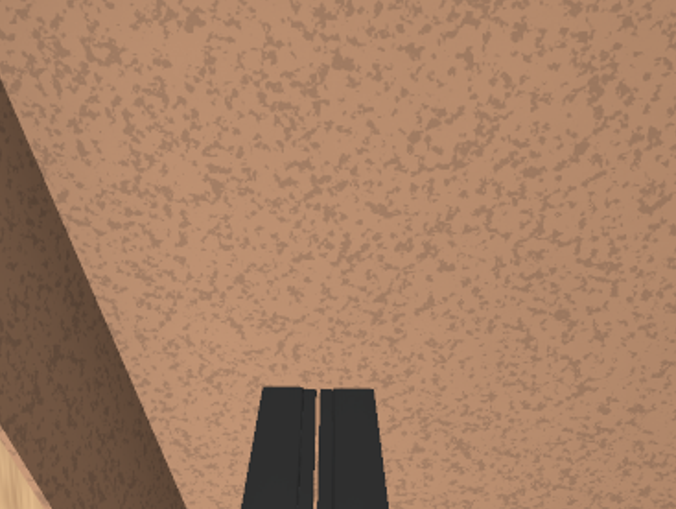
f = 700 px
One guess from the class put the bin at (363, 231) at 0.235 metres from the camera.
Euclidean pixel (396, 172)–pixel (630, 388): 0.108 metres
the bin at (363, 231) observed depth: 0.194 metres
